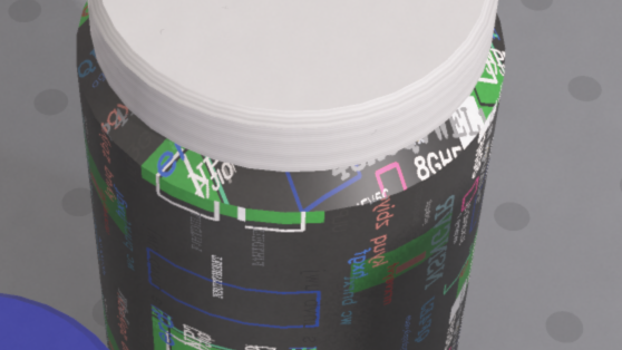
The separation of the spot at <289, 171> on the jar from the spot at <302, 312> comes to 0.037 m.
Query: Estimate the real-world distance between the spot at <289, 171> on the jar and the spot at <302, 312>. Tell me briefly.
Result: 0.037 m
